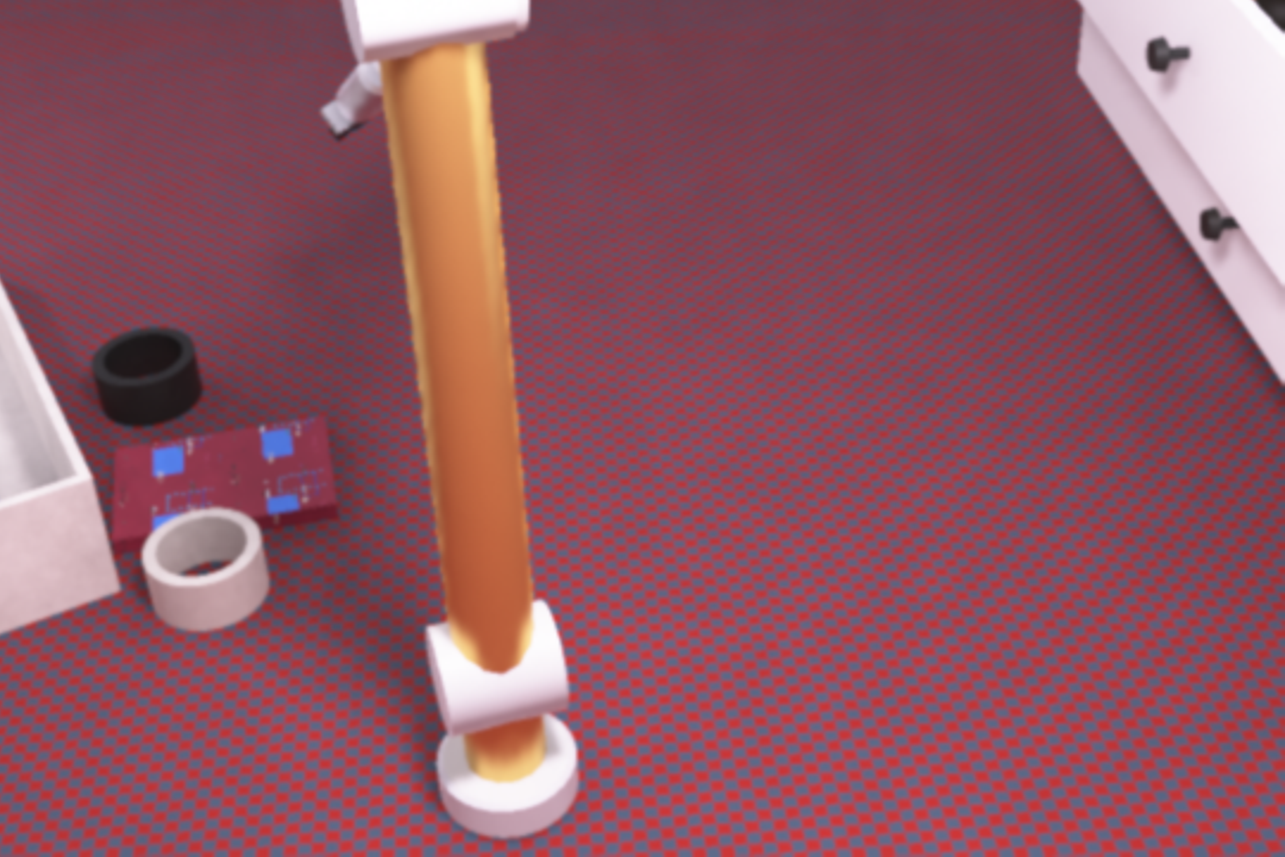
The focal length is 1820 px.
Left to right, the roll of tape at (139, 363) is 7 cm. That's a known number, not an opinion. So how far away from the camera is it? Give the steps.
True span ≈ 7.0 cm (as stated)
Edge pixels: (99, 389), (196, 364)
Apparent span = √((196 - 99)² + (389 - 364)²) = 100 px
Depth = focal length × true span / apparent span = 1820 × 7.0 / 100 = 127.4 cm
